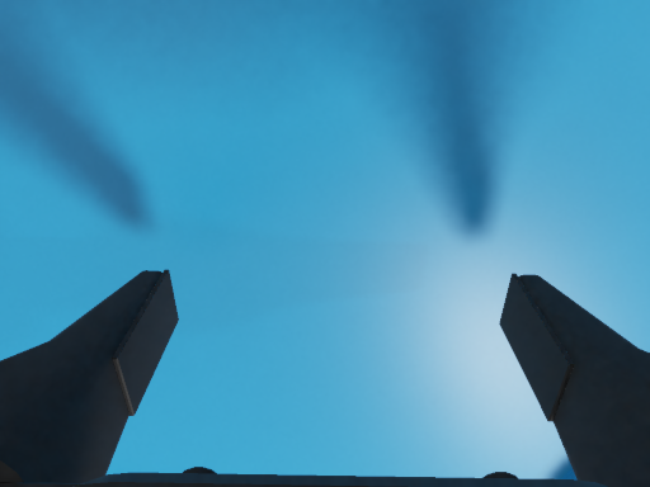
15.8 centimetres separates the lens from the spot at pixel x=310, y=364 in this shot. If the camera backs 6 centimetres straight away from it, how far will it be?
21.8 centimetres

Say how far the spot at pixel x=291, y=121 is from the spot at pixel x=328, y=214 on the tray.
2.8 centimetres

